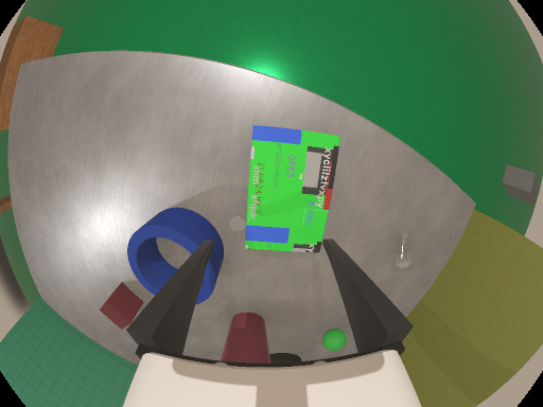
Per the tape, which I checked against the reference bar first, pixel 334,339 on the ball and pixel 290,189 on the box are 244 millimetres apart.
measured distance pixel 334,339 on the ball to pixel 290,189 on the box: 244 millimetres
